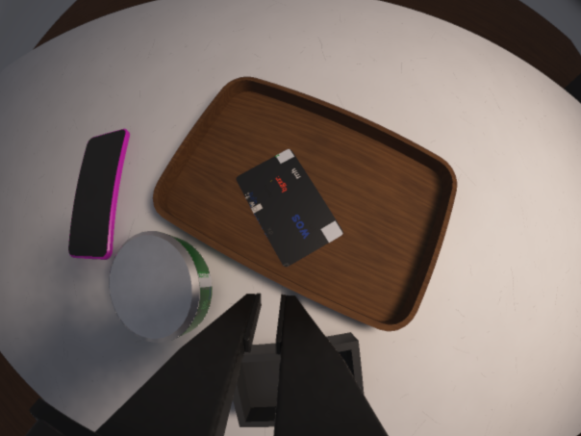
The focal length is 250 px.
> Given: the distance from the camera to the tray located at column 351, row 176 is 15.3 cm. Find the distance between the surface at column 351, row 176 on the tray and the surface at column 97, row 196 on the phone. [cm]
The segment joining the surface at column 351, row 176 on the tray and the surface at column 97, row 196 on the phone has a length of 18.6 cm.
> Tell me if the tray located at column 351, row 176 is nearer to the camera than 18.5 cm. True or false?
true
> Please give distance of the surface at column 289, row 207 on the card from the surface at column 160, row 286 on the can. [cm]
Measured point to point, the surface at column 289, row 207 on the card and the surface at column 160, row 286 on the can are 8.6 cm apart.
